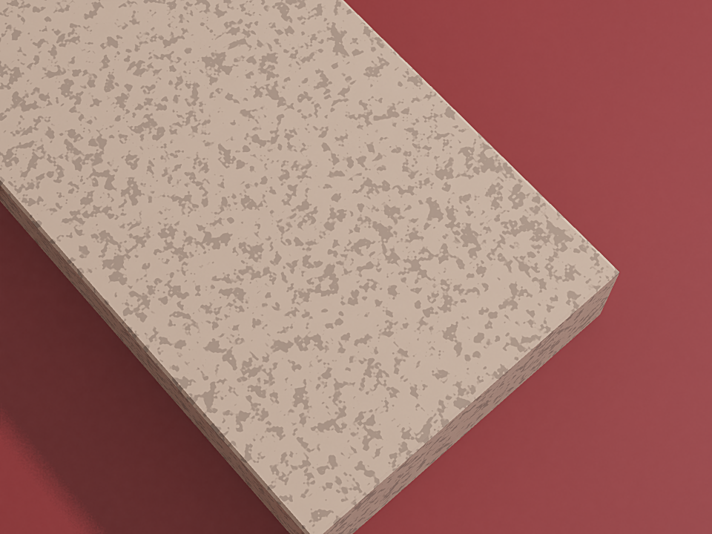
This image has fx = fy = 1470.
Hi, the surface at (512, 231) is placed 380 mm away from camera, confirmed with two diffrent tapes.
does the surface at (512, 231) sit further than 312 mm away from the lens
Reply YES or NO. YES.
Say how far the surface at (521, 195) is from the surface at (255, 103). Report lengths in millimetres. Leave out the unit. 75
